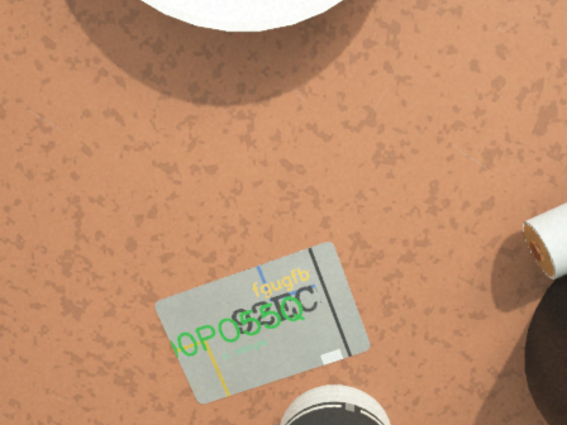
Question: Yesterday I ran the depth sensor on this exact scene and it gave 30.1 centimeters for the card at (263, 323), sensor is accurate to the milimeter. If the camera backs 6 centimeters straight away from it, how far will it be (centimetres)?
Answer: 36.1

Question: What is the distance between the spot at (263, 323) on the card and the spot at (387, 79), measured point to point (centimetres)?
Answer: 15.9

